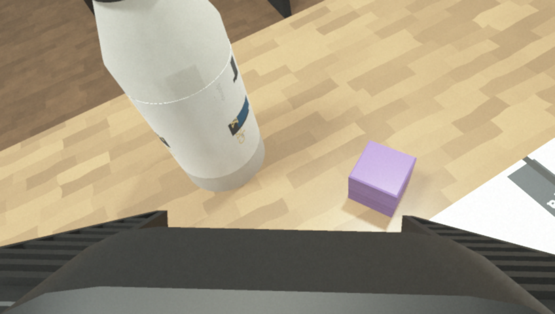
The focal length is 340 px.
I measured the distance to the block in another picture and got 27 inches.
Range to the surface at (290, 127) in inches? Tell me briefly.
Roughly 7.9 inches.
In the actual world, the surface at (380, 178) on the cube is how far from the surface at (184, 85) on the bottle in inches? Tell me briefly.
Roughly 3.5 inches.
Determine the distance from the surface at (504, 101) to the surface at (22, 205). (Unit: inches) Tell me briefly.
I get 11.1 inches.
